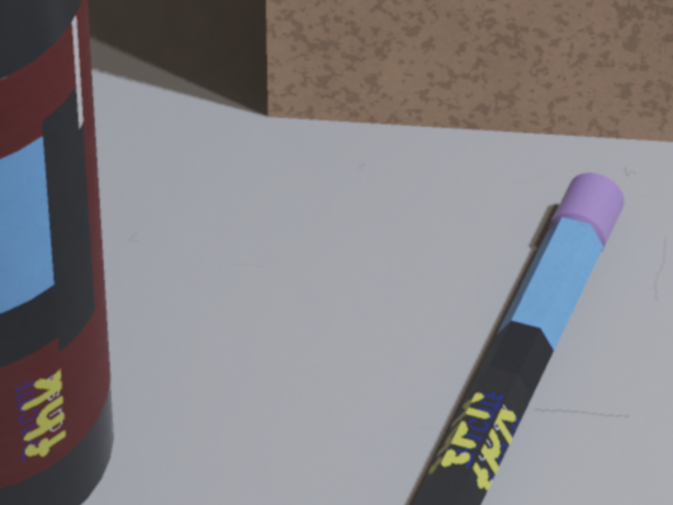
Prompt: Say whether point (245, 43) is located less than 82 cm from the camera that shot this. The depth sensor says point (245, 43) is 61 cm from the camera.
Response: yes

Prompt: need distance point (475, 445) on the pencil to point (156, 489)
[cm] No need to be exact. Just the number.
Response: 5

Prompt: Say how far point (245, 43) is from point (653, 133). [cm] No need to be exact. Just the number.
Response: 7

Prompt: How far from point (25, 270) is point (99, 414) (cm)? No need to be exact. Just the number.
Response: 4

